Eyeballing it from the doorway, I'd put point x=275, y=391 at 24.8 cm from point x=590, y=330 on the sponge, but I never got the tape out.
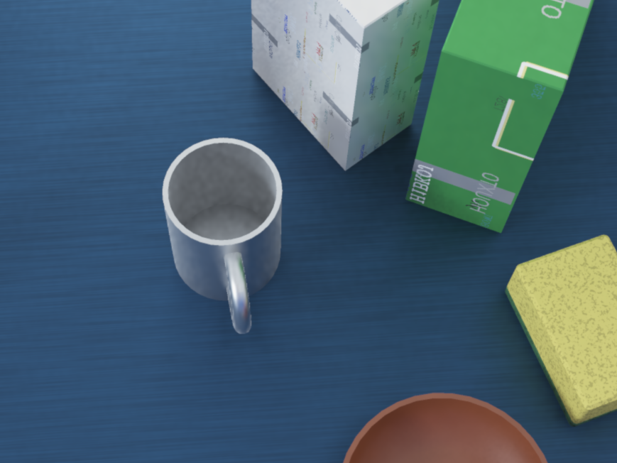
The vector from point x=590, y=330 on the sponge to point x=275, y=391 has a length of 18.7 cm.
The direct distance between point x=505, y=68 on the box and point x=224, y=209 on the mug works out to 22.5 cm.
